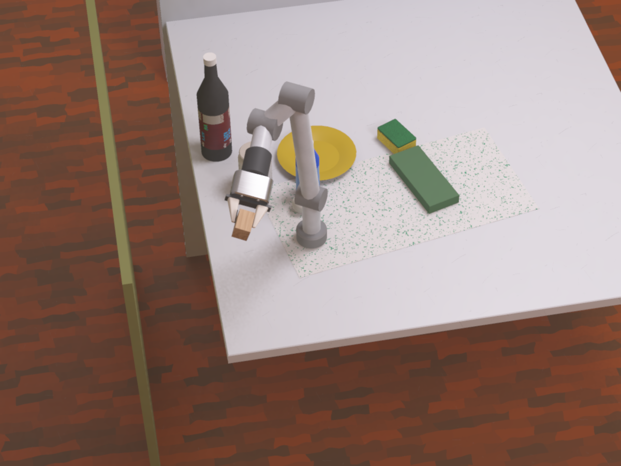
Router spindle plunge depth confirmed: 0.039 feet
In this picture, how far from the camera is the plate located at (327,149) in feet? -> approximately 11.8 feet
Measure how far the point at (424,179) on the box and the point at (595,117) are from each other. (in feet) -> approximately 1.7 feet
